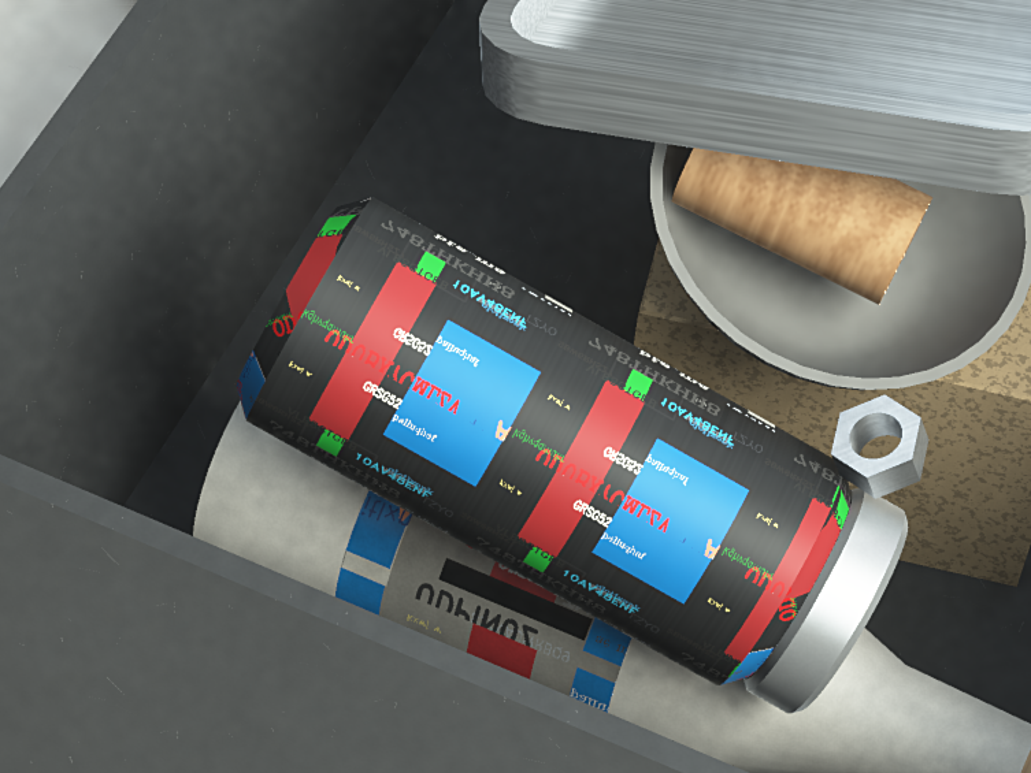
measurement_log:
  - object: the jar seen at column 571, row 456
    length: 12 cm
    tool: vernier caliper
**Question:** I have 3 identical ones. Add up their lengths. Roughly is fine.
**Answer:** 36 cm.

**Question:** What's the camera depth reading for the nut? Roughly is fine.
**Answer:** 64 cm.

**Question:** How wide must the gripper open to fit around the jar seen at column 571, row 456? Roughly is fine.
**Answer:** 5 cm.

